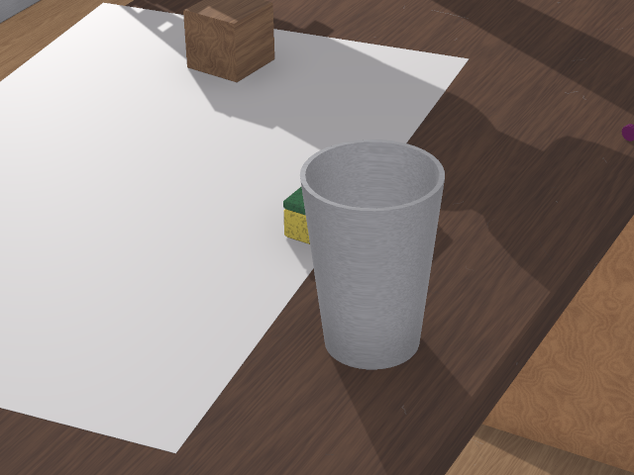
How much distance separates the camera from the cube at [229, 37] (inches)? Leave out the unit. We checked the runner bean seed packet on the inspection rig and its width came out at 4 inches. 47
